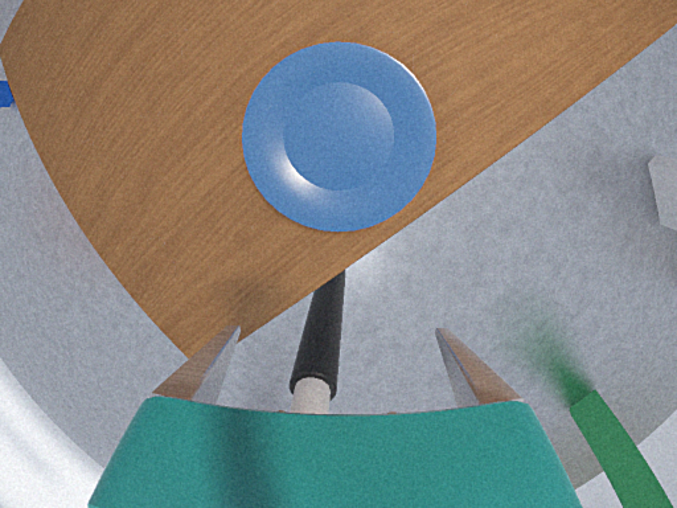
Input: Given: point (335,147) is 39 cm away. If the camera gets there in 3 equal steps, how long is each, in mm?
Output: 130 millimeters
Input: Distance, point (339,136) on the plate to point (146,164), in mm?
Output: 317 millimeters
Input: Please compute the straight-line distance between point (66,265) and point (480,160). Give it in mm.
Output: 2040 millimeters
